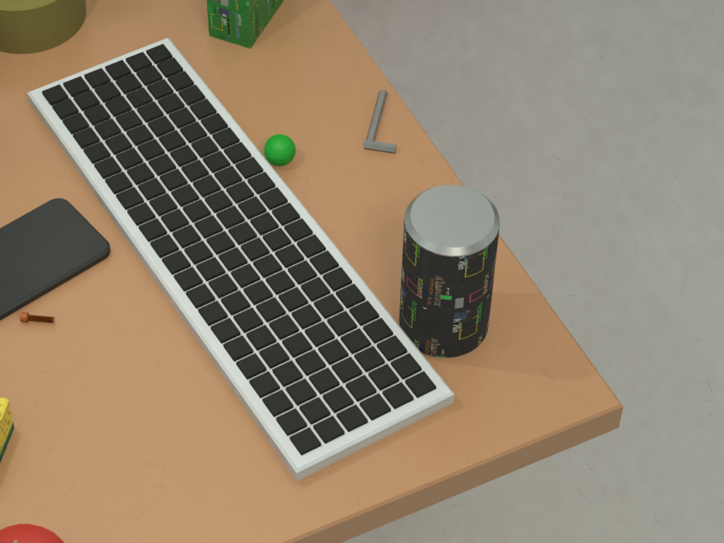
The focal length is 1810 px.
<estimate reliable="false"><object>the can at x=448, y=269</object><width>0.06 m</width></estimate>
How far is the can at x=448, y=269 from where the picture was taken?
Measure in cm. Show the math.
Physical size ≈ 6.5 cm
Endpoints: (401, 266), (493, 276)
Size in pixels = √((493 - 401)² + (276 - 266)²) = 93 px
Depth = focal length × physical size / size in pixels = 1810 × 6.5 / 93 = 126.5 cm
